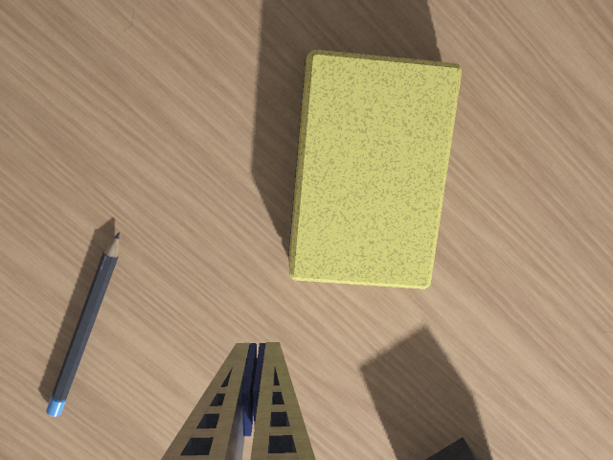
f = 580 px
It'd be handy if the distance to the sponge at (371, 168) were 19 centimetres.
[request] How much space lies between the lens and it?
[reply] about 24.3 centimetres
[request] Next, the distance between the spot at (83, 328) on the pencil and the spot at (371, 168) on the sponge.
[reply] about 15.5 centimetres
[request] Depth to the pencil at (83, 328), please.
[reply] about 27.5 centimetres
